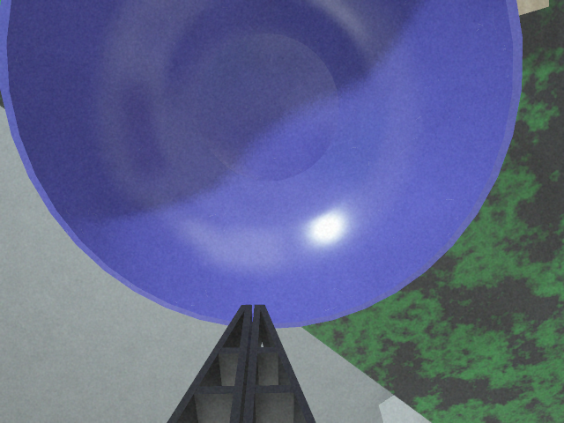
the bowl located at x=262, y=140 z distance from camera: 0.177 m
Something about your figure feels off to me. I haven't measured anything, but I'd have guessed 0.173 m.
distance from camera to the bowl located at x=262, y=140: 0.177 m
